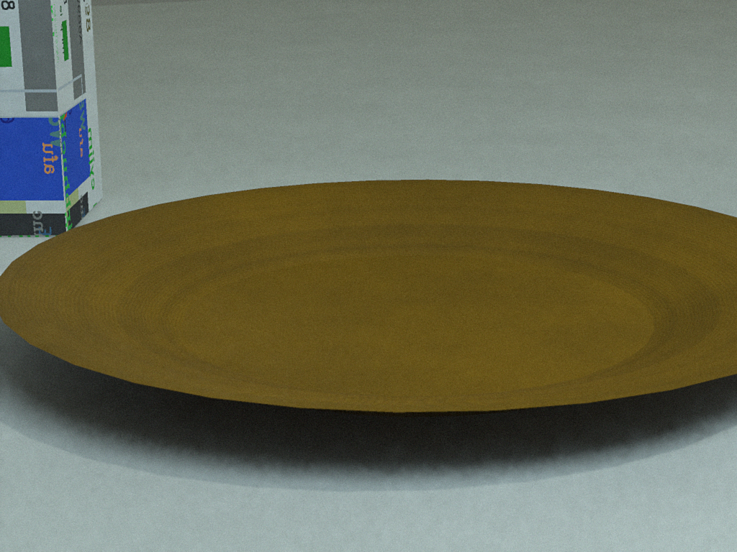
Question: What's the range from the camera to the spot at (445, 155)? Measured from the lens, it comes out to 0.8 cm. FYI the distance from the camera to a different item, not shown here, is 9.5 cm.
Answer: I think there's been a mix-up: it looks like 64.5 cm, not 0.8 cm.

